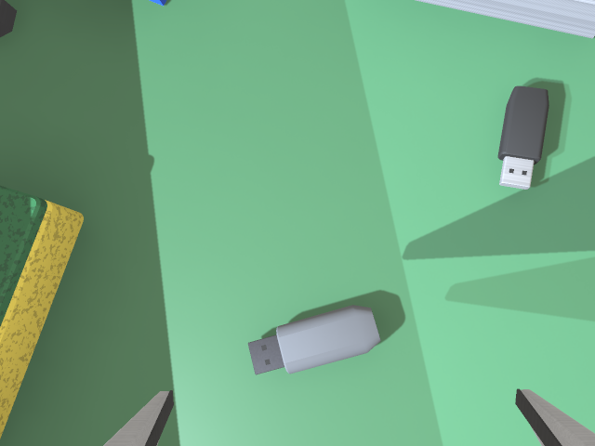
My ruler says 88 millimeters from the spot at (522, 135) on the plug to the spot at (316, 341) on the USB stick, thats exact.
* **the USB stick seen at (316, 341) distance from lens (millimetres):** 146
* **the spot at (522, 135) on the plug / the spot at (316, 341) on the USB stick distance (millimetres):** 88
